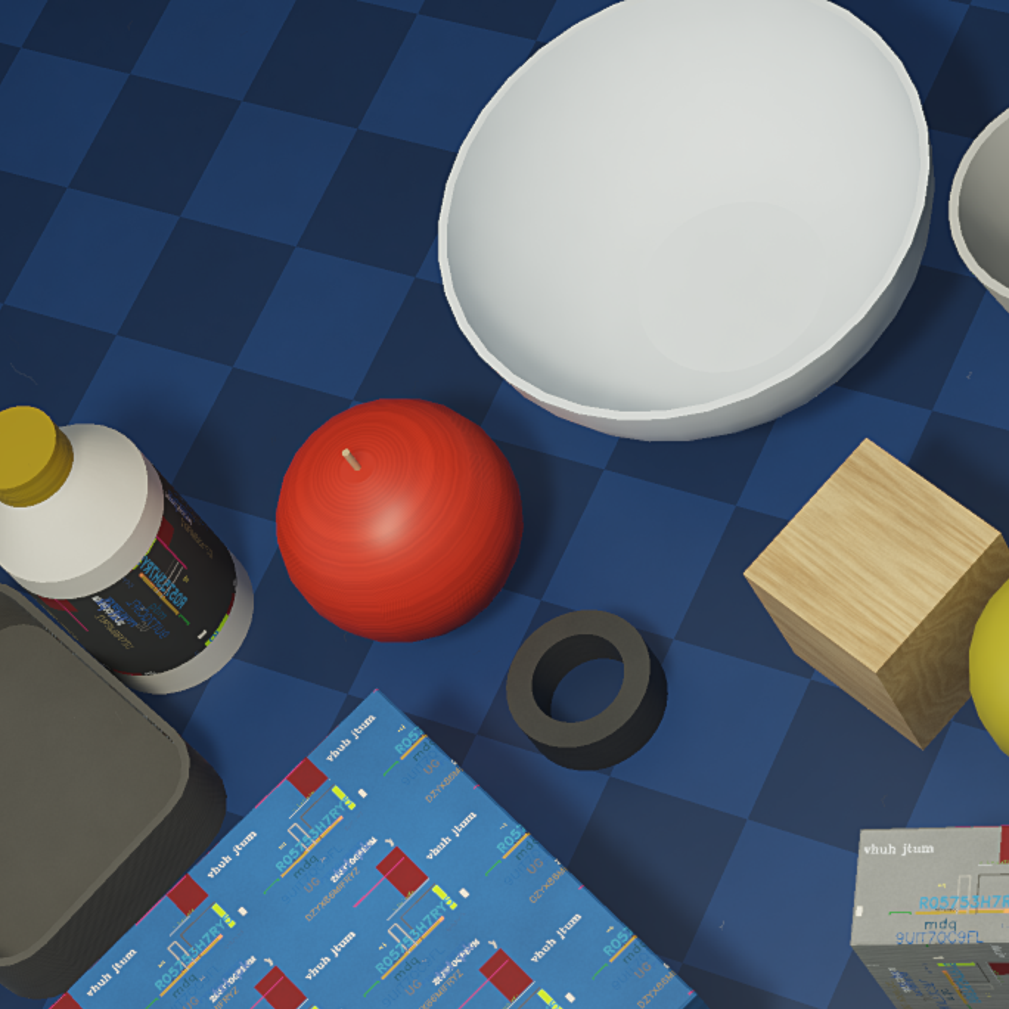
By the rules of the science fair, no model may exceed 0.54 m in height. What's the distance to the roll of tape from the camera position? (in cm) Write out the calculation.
True size ≈ 4.8 cm
Edges: (527, 735), (646, 645)
Size in the image = √((646 − 527)² + (735 − 645)²) = 149 px
Focal length ≈ 3820 px
Depth = focal length × true size ÷ size in the image = 3820 × 4.8 ÷ 149 = 123.1 cm
